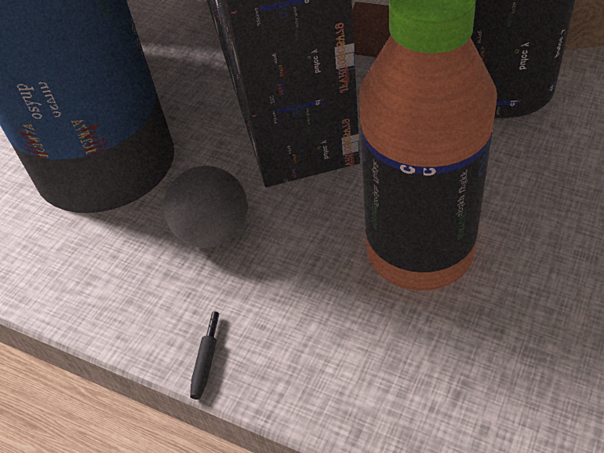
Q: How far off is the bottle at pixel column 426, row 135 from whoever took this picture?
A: 25.7 cm
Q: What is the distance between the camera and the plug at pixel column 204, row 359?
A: 30.3 cm
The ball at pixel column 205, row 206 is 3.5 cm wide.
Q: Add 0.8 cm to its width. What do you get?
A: 4.3 cm
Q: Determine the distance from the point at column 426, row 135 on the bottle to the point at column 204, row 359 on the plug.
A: 12.7 cm
